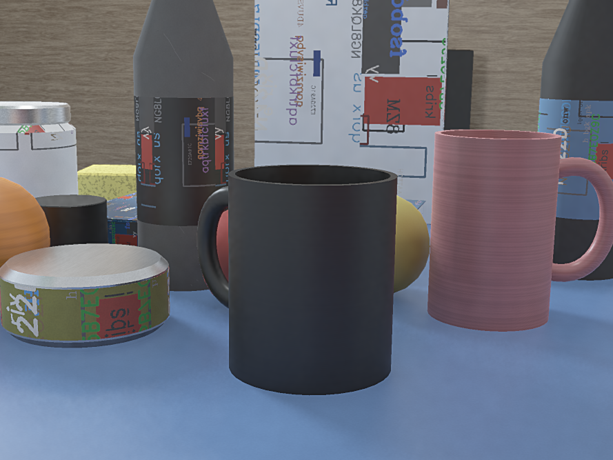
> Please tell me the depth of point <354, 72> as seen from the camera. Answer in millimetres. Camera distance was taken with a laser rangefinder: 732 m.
That 732 m doesn't fit this picture. I'd estimate 732 mm.
